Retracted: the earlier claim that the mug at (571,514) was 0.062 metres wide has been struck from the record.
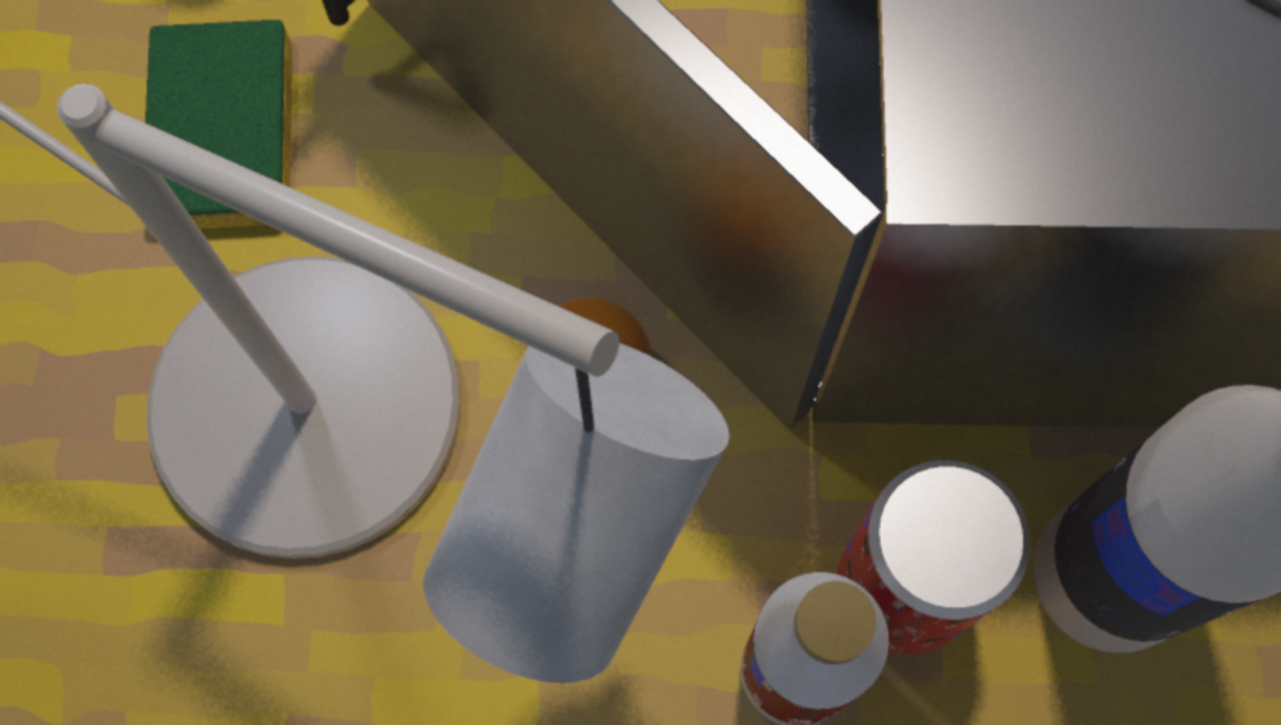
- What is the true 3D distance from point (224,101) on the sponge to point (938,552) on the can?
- 0.434 metres
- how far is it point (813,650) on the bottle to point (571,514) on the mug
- 0.147 metres
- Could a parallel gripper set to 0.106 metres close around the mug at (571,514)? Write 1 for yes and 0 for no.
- 1
